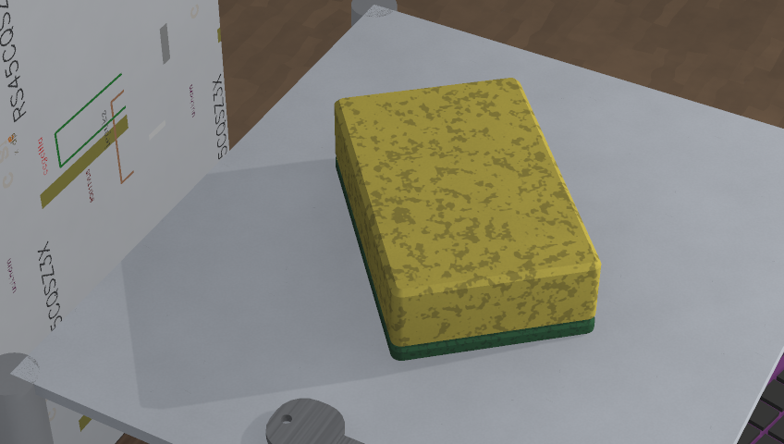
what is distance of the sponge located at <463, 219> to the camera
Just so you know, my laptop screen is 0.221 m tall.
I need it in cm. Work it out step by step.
Real size: about 8.0 cm
Endpoints: (355, 232), (572, 200)
Apparent size = sqrt((572 - 355)^2 + (232 - 200)^2) = 219 px
Focal length: about 1700 px
Distance from the camera = focal length * real size / apparent size = 1700 * 8.0 / 219 = 62.1 cm
